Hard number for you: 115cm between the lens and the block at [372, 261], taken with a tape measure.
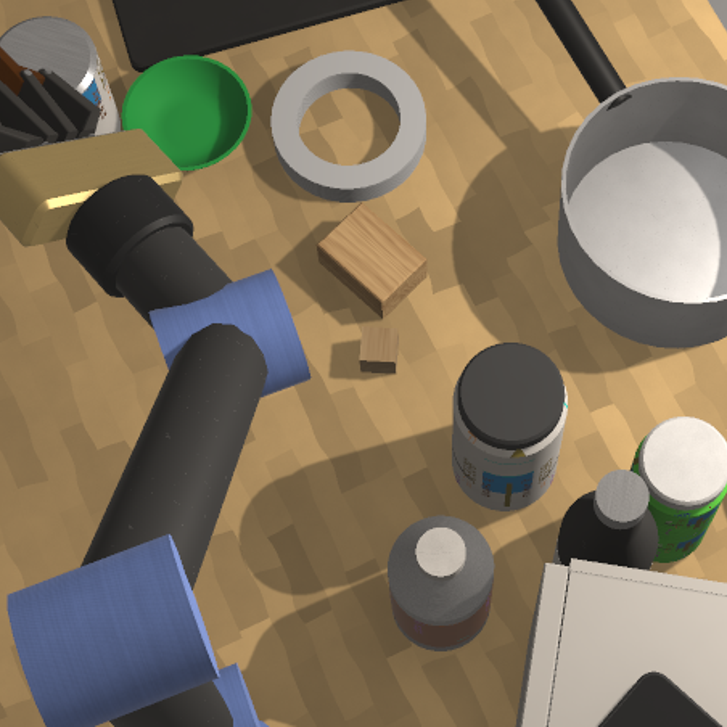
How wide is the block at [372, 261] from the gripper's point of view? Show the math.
Depth ≈ 115.0 cm (as stated)
Opposite edges: (334, 226), (409, 293)
Size in pixels = √((409 - 334)² + (293 - 226)²) = 101 px
Focal length ≈ 1870 px
Physical size = depth × size in pixels / focal length = 115.0 × 101 / 1870 = 6.2 cm
